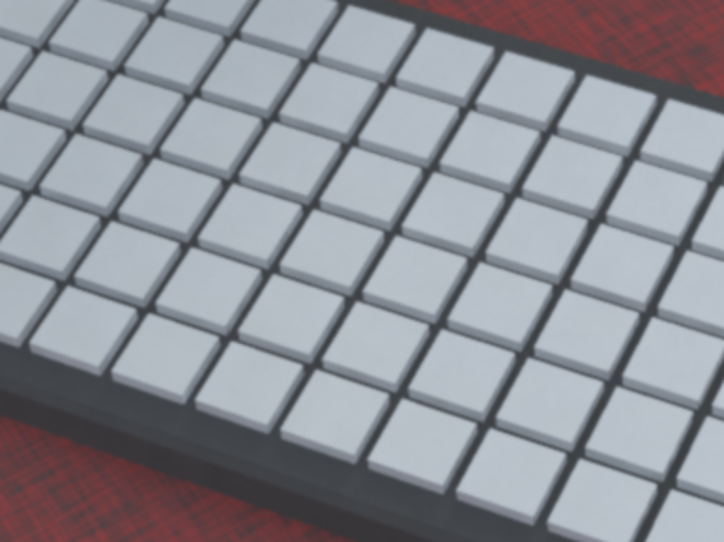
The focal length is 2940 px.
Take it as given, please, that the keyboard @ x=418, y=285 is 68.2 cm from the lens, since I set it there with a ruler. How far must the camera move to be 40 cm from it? 28.2 cm
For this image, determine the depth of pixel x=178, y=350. approx. 67.4 cm
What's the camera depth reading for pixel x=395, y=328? approx. 67.4 cm
